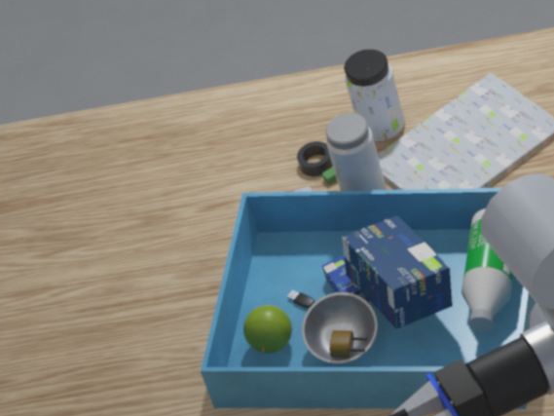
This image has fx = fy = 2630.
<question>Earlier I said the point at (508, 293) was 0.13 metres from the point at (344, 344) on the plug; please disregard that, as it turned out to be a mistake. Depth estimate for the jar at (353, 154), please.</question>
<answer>3.39 metres</answer>
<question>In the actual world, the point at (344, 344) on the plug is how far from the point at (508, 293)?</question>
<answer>0.22 metres</answer>
